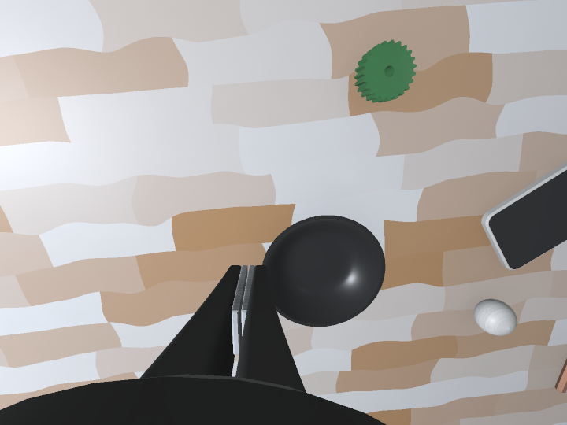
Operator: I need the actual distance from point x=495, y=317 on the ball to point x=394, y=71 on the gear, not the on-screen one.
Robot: It's about 23.8cm.
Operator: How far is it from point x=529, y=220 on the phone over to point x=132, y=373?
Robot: I'd say 41.1cm.
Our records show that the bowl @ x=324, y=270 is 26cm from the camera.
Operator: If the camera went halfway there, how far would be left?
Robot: It works out to 13cm.
